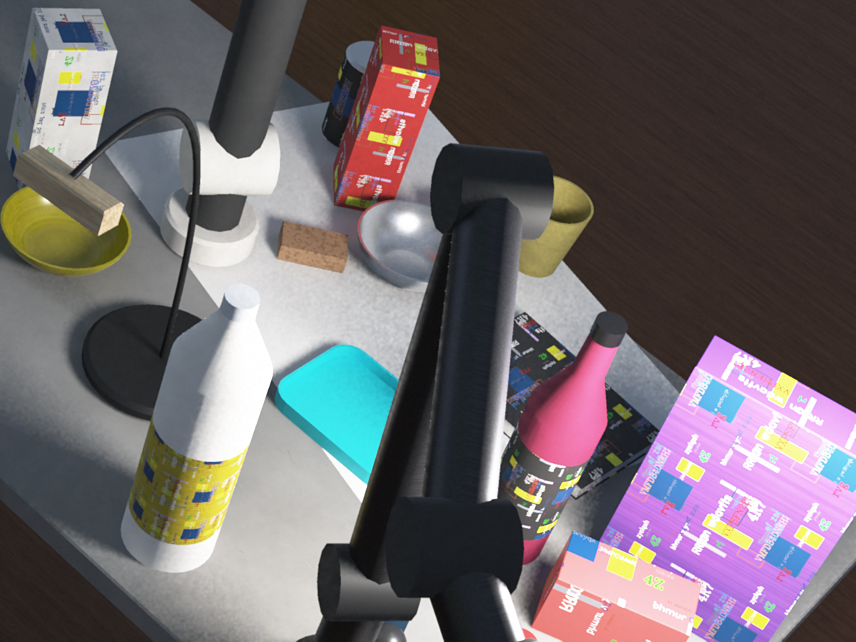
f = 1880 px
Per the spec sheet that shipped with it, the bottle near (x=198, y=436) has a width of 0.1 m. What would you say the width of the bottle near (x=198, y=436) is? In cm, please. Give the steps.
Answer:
Physical size ~ 10.0 cm (given)
There's nothing to calculate: the width is 10.0 cm.
